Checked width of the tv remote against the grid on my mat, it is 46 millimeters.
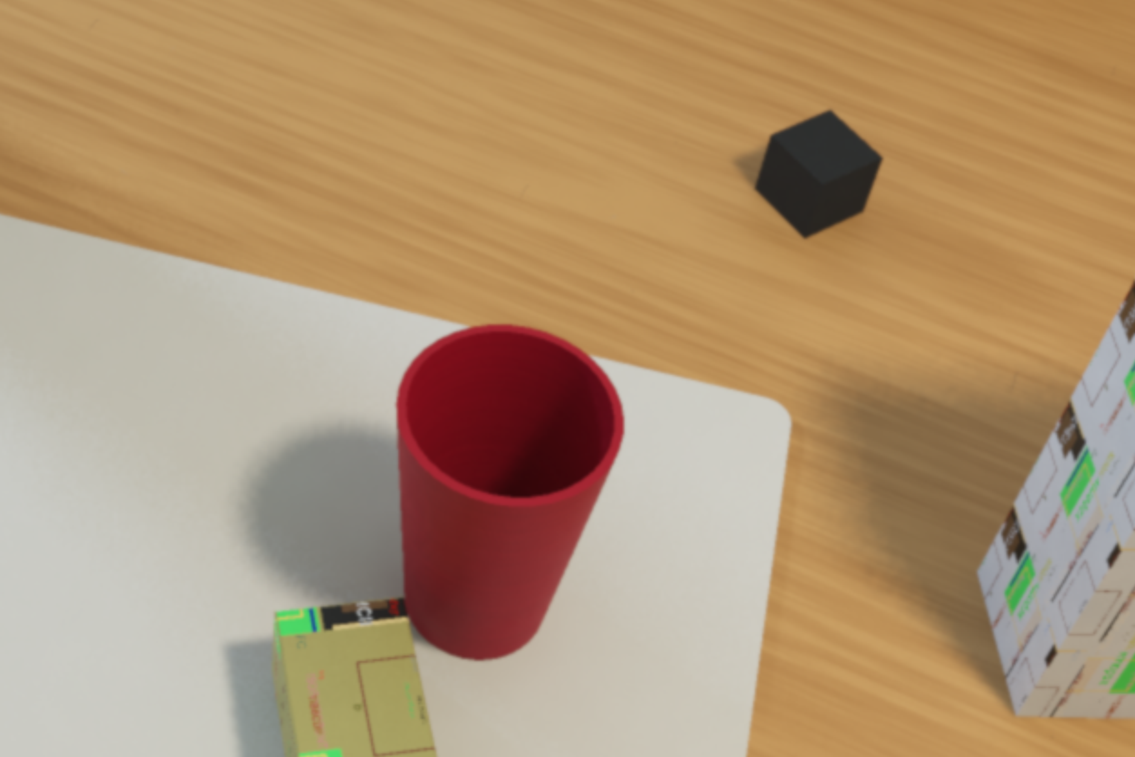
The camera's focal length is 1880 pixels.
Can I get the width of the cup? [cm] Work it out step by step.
Distance from the camera ≈ 55.4 cm
Opposite edges: (400, 492), (600, 492)
Apparent size = 600 - 400 = 200 px
True size = distance from the camera · apparent size / focal length = 55.4 · 200 / 1880 = 5.9 cm
